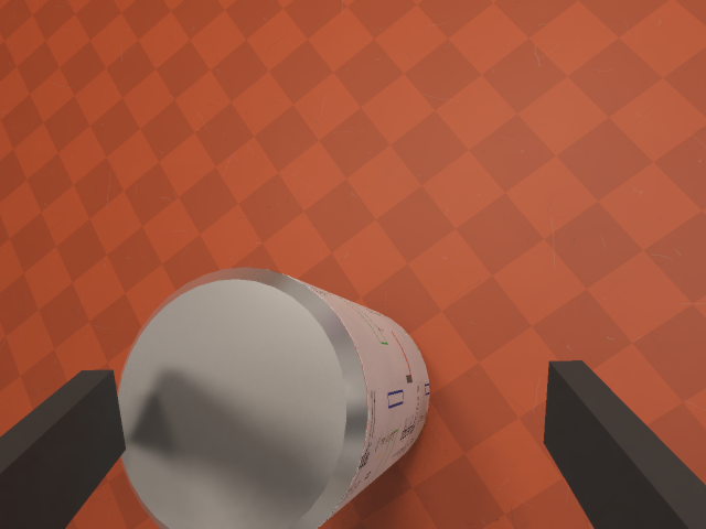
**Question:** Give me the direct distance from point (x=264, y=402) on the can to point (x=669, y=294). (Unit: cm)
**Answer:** 16.8 centimeters

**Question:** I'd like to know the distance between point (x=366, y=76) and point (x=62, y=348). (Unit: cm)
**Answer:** 22.5 centimeters

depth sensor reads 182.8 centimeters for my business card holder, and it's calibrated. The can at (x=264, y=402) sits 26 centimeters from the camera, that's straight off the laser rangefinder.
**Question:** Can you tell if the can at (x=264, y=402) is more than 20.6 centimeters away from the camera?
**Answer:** yes

